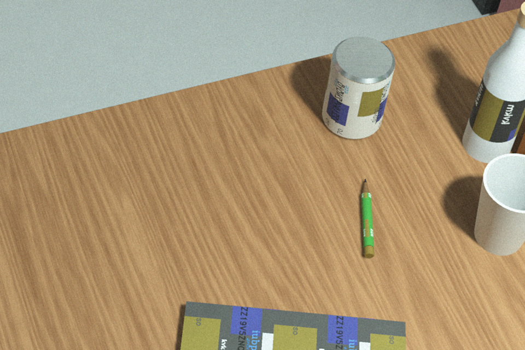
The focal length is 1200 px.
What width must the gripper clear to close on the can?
0.07 metres
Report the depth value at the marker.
1.37 metres
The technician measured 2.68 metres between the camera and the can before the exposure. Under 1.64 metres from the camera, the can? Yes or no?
No
